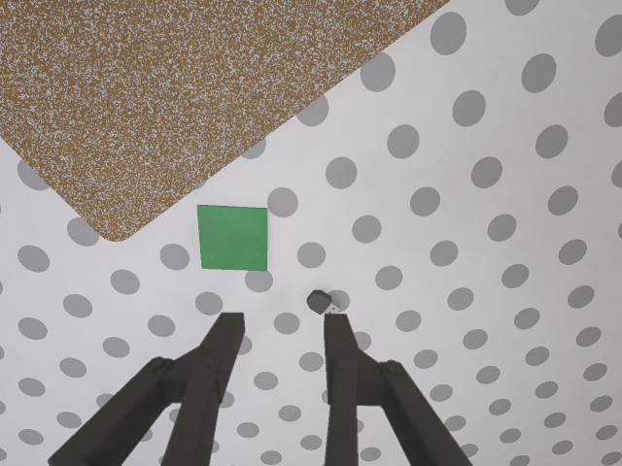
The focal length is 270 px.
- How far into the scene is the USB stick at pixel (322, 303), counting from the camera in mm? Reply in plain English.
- It's 242 millimetres away.
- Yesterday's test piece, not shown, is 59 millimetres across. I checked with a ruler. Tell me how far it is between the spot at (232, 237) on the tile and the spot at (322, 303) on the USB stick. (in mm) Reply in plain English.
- Roughly 97 millimetres.
